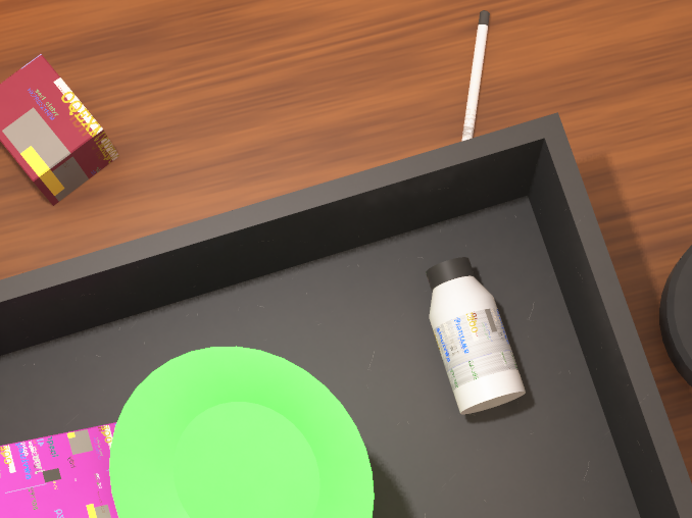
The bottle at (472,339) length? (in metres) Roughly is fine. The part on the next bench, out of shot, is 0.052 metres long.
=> 0.1
